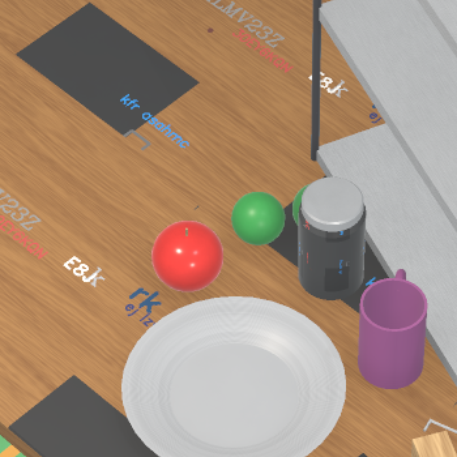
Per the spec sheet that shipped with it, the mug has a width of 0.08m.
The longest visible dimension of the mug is 0.14m.
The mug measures 0.08m across.
